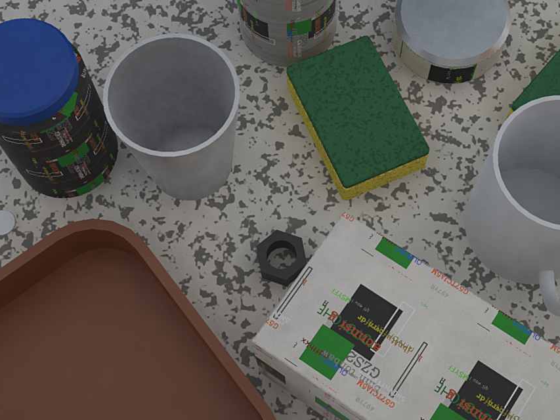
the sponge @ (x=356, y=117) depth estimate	69.2 cm
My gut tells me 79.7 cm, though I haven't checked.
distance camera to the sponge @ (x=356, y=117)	69.2 cm
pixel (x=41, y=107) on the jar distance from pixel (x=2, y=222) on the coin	14.9 cm
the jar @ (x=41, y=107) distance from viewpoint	58.5 cm
